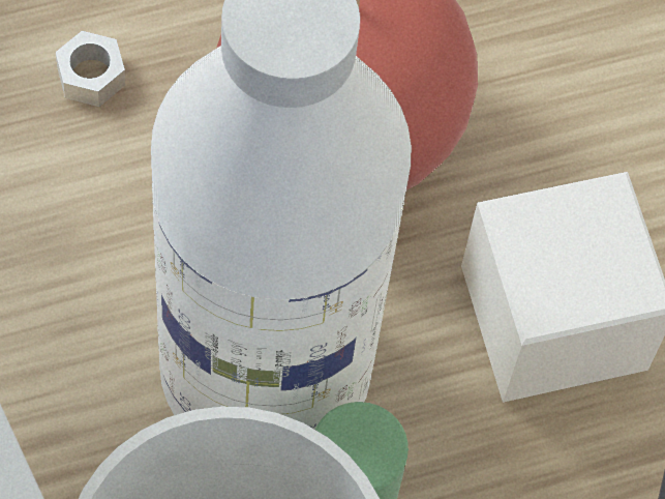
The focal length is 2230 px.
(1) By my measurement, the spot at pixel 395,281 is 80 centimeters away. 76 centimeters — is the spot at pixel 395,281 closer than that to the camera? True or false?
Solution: false
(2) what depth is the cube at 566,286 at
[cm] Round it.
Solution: about 74 centimeters
